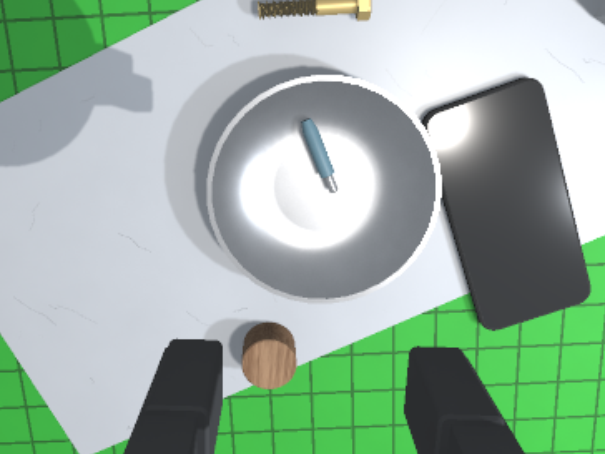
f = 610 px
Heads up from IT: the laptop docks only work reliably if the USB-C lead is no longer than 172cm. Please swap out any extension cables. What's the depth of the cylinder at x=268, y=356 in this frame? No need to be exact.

Approximately 36cm.

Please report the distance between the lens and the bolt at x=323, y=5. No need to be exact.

Approximately 32cm.

